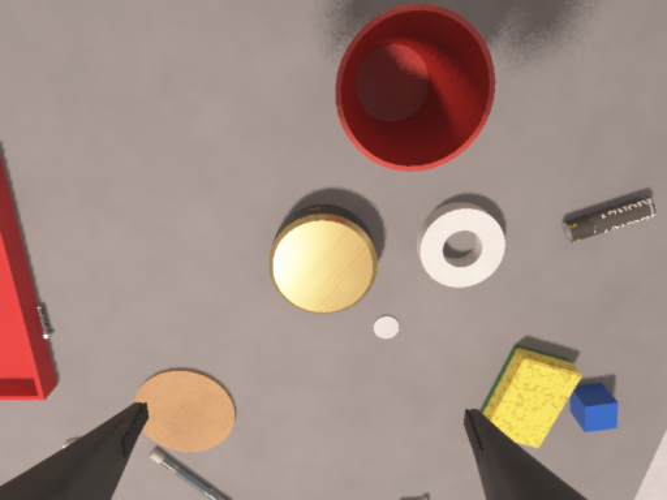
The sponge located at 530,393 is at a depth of 43 centimetres.
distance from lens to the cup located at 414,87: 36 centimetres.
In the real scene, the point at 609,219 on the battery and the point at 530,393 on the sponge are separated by 17 centimetres, point to point.
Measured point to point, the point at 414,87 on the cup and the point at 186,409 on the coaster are 36 centimetres apart.
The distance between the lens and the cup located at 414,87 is 36 centimetres.
